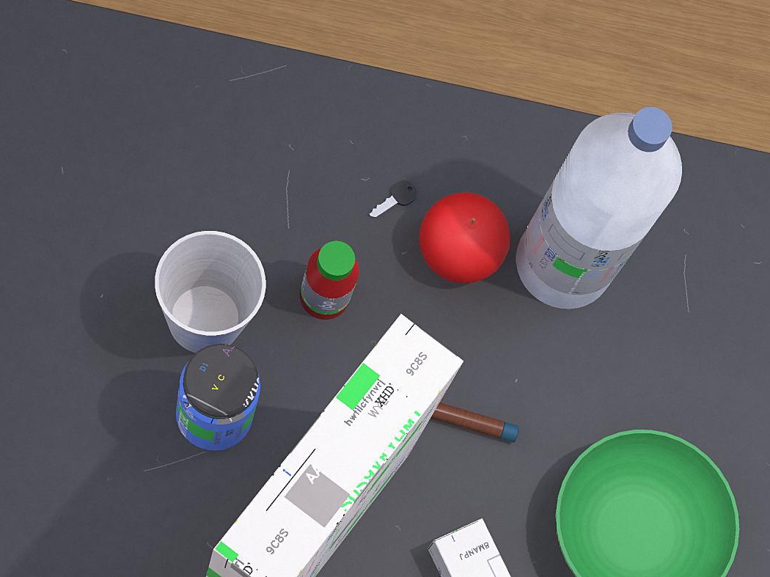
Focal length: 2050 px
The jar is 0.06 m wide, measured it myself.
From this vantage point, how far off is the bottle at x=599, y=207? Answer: Around 1.54 m.
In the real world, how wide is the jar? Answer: 0.06 m.
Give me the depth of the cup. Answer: Around 1.7 m.
